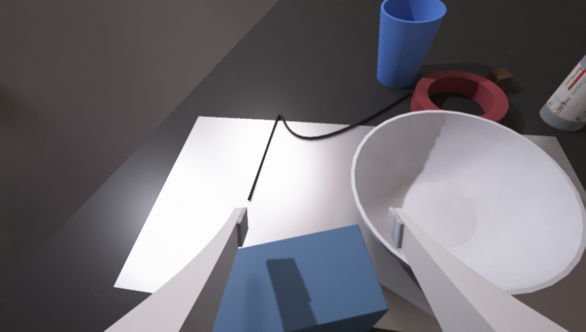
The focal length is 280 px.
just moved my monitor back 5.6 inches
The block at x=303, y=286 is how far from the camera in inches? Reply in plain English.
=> In camera coordinates, the block at x=303, y=286 has a depth of 6.8 inches.
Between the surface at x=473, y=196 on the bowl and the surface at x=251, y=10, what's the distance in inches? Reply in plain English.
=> Measured in 3D, the distance from the surface at x=473, y=196 on the bowl to the surface at x=251, y=10 is 108.7 inches.
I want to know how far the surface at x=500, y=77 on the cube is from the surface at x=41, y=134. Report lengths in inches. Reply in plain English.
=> A straight line from the surface at x=500, y=77 on the cube to the surface at x=41, y=134 would be 90.1 inches long.
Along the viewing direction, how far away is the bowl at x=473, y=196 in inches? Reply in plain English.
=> The depth at the bowl at x=473, y=196 is 11.3 inches.
